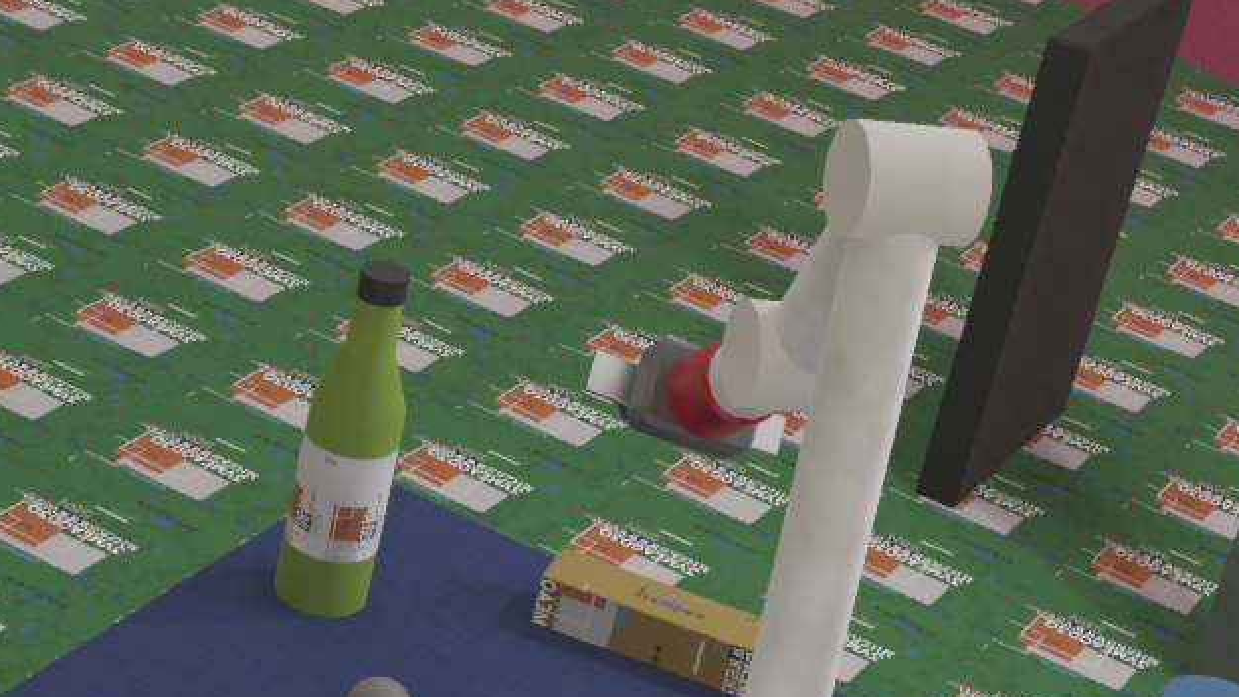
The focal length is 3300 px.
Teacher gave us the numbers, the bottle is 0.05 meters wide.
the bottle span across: 0.05 meters
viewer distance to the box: 1.82 meters
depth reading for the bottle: 1.77 meters
